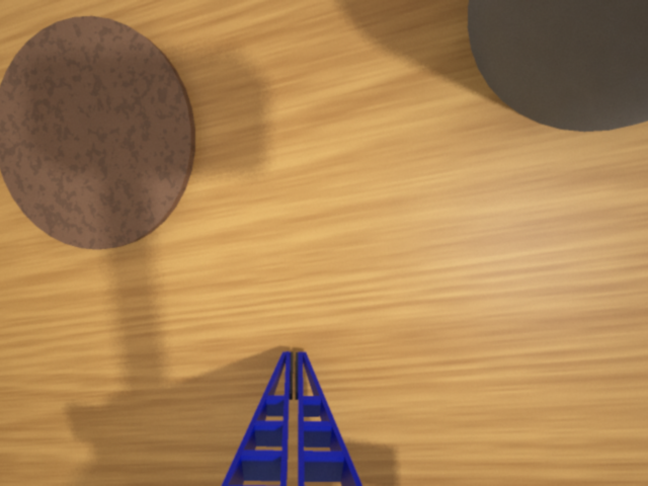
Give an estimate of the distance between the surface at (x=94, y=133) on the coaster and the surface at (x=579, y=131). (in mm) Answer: 179 millimetres
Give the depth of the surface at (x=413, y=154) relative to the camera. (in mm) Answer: 134 millimetres
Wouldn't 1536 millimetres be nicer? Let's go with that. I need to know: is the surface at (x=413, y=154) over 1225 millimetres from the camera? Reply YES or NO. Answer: NO
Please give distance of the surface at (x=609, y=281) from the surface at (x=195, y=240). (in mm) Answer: 150 millimetres
